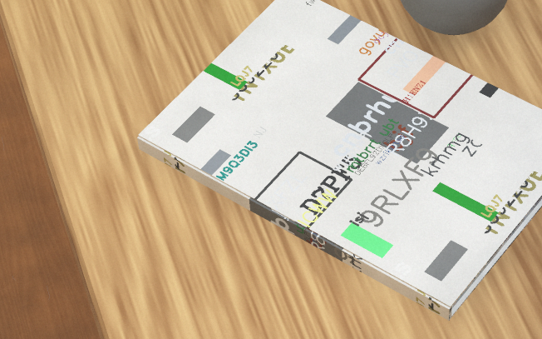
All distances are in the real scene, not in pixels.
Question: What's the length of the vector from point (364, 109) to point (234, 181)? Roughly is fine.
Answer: Point (364, 109) and point (234, 181) are 7 cm apart.

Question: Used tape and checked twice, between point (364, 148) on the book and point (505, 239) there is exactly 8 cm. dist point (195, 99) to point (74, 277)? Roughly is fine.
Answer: The Euclidean distance from point (195, 99) to point (74, 277) measures 109 cm.

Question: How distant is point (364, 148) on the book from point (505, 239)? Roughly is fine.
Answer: Point (364, 148) on the book and point (505, 239) are 8 cm apart.

